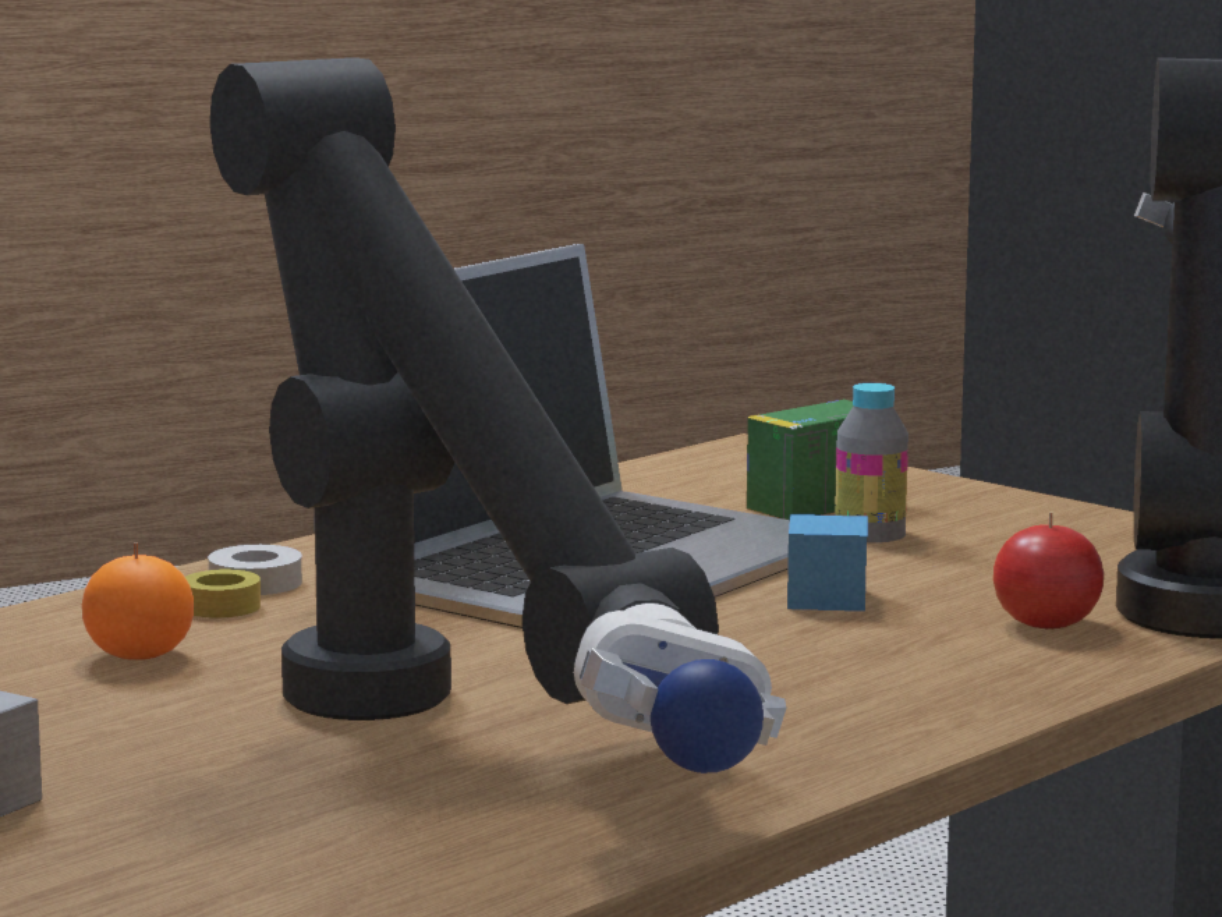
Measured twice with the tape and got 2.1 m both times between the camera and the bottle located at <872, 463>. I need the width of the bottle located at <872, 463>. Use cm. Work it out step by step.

Depth = 210.0 cm (given)
Endpoints: (836, 461), (906, 463)
Size in pixels = √((906 − 836)² + (463 − 461)²) = 70 px
Focal length ≈ 2920 px
Physical size = depth × size in pixels / focal length = 210.0 × 70 / 2920 = 5.0 cm
